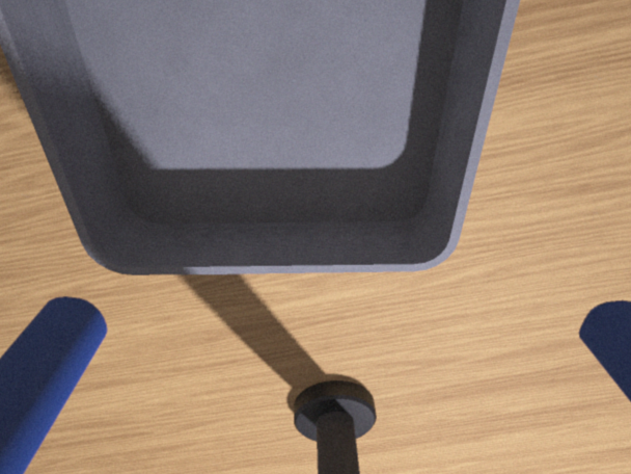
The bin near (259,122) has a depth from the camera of 0.25 metres.
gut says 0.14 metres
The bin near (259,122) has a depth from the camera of 0.25 metres.
